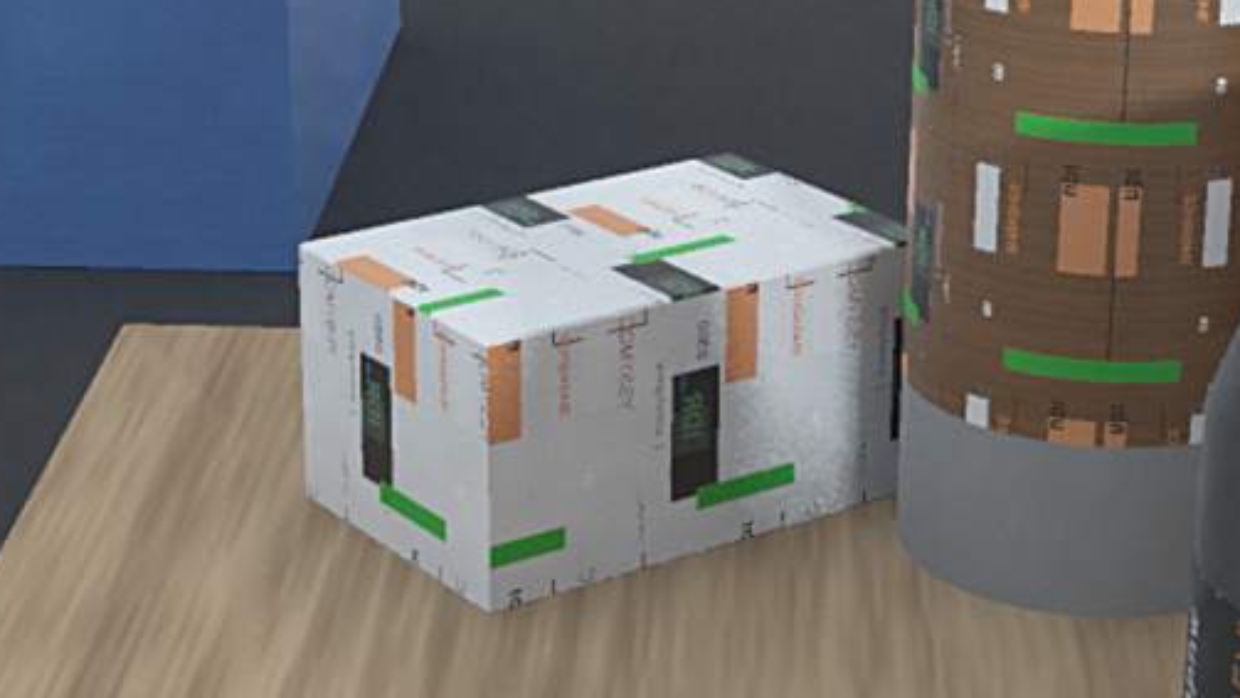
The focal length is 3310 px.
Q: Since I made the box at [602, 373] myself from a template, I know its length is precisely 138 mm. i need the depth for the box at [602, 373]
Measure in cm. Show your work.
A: Physical span = 13.8 cm (as stated)
Edges: (307, 447), (902, 320)
Span in the image = √((902 − 307)² + (447 − 320)²) = 608 px
Distance = focal length × physical span ÷ span in the image = 3310 × 13.8 ÷ 608 = 75.1 cm
